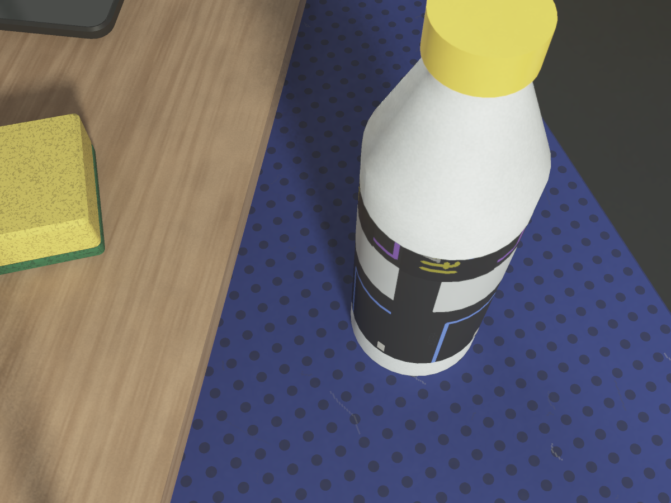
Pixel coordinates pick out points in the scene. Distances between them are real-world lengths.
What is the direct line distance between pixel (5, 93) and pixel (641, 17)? 1.661 m.
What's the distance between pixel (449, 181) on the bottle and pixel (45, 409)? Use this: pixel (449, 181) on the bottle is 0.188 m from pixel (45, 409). 0.188 m.
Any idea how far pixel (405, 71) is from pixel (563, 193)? 0.108 m.
